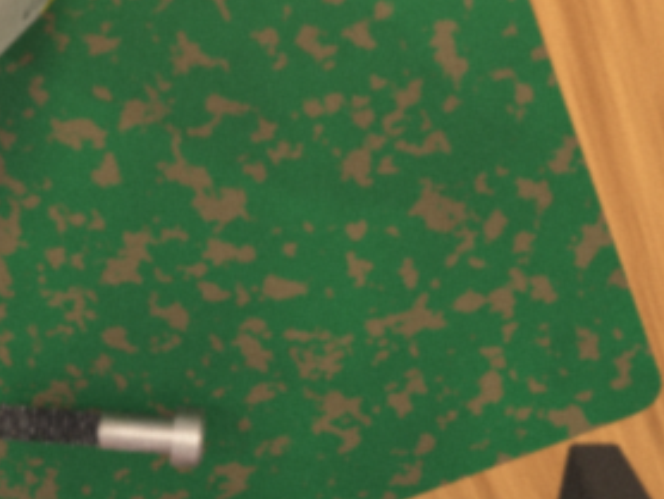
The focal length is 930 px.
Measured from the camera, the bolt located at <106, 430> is 11 inches away.
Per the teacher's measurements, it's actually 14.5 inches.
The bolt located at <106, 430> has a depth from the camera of 14.5 inches.
